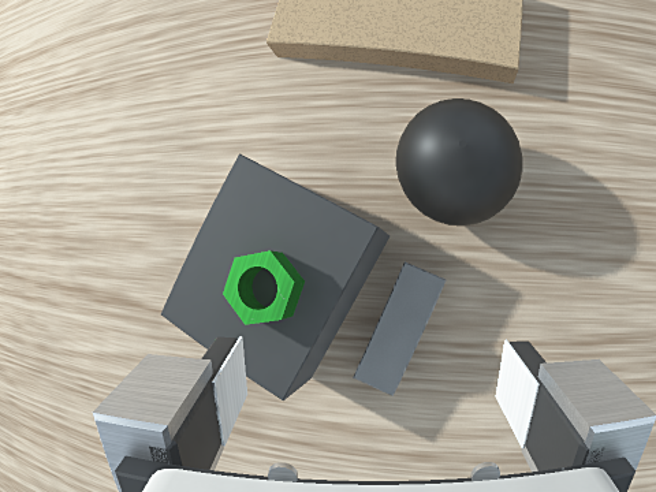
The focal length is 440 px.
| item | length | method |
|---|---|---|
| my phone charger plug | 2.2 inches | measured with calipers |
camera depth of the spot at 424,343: 9.8 inches
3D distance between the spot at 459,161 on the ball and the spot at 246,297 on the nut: 4.7 inches
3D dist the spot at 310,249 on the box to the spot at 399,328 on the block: 2.7 inches
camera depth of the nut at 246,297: 8.3 inches
